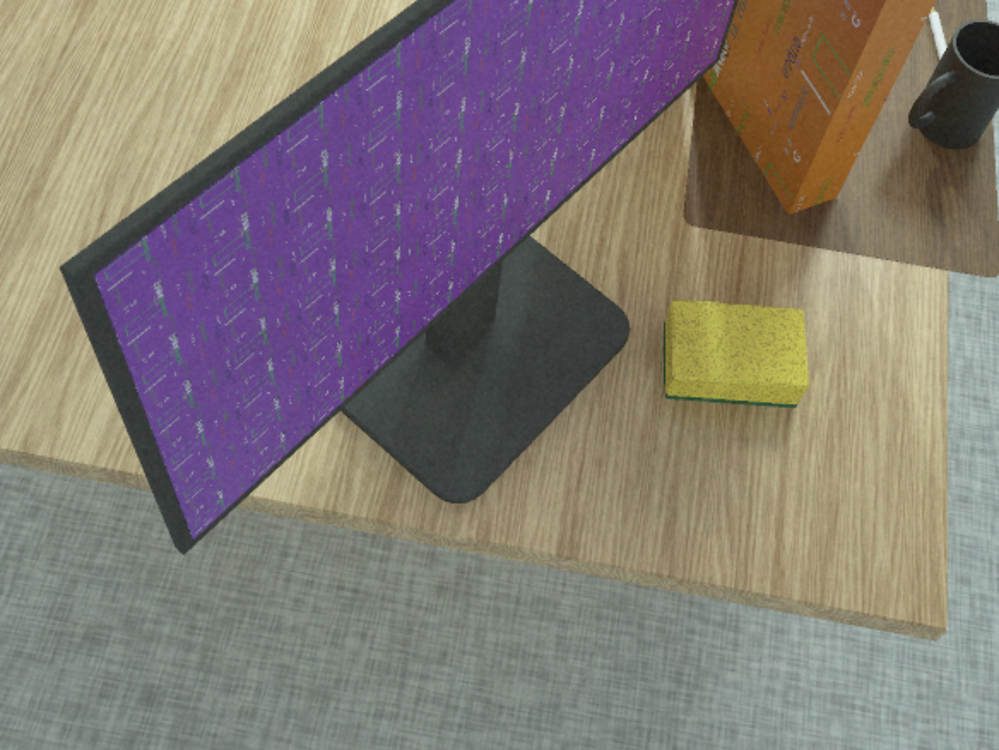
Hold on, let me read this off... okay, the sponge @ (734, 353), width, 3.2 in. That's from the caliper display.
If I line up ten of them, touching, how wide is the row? 32 in
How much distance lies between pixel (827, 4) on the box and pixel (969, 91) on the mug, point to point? 9.4 in
